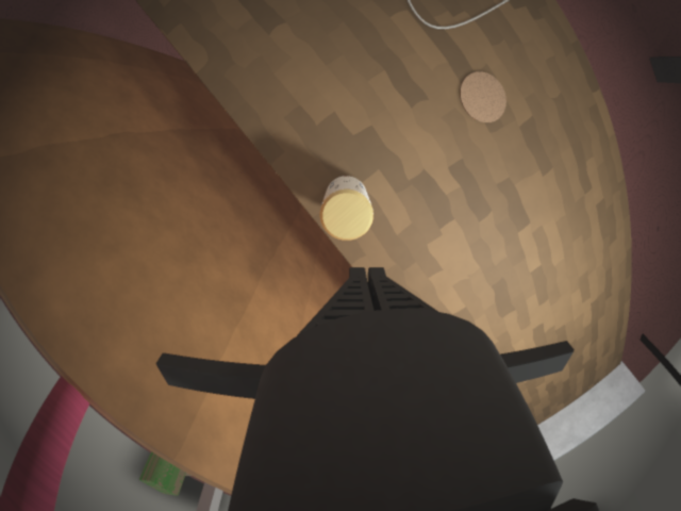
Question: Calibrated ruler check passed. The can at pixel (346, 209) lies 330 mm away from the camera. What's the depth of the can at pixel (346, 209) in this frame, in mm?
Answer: 330 mm

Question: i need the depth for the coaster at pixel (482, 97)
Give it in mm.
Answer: 362 mm

